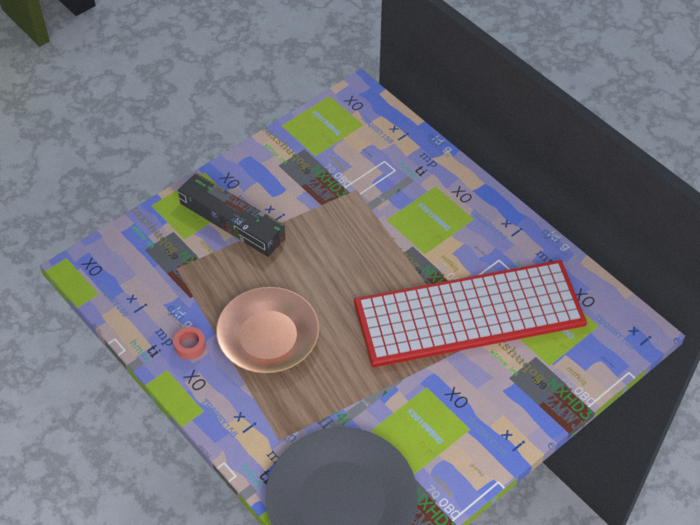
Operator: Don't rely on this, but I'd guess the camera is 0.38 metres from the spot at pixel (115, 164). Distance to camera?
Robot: 3.29 metres
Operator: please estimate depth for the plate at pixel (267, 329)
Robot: 1.95 metres
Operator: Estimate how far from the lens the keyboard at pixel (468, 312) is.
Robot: 1.96 metres
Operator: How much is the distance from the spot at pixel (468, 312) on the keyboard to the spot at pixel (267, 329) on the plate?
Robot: 0.33 metres
